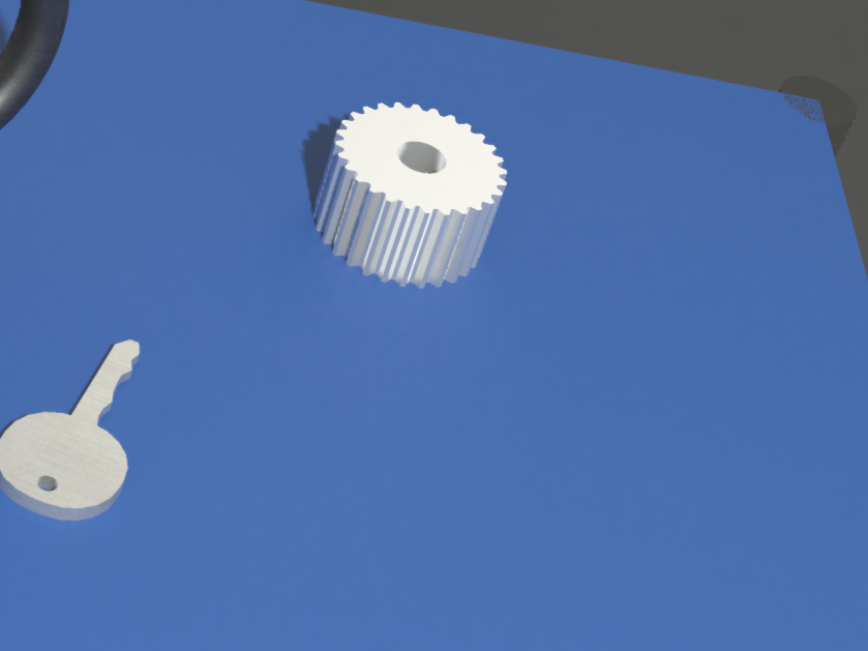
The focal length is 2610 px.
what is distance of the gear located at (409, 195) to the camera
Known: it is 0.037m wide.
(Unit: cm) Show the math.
Real size = 3.7 cm (as stated)
Endpoints: (326, 165), (490, 225)
Apparent size = √((490 − 326)² + (225 − 165)²) = 175 px
Distance from the camera = focal length × real size ÷ apparent size = 2610 × 3.7 ÷ 175 = 55.2 cm
